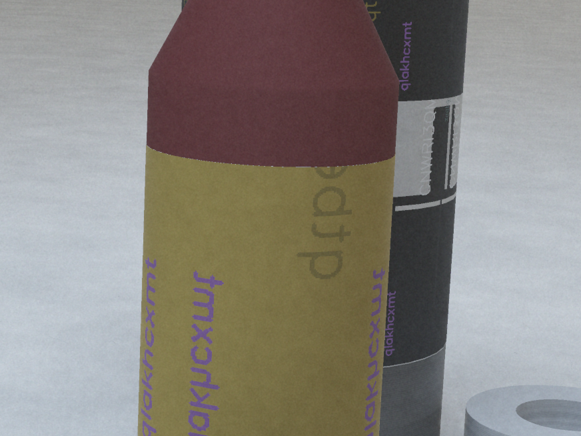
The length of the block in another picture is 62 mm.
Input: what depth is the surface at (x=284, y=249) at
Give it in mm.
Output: 372 mm.
